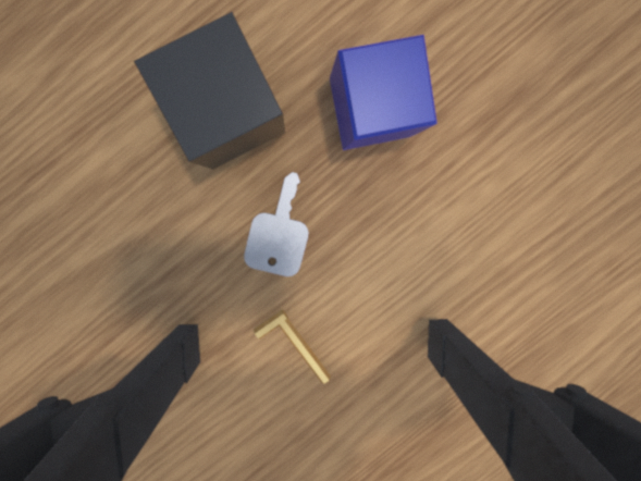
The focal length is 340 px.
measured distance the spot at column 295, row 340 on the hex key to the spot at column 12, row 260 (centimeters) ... 12.4
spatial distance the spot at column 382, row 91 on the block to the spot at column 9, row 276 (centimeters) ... 16.9
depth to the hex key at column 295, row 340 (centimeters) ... 15.1
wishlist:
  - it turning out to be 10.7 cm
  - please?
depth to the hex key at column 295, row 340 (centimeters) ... 15.1
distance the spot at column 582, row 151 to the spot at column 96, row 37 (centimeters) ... 21.3
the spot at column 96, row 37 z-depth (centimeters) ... 13.3
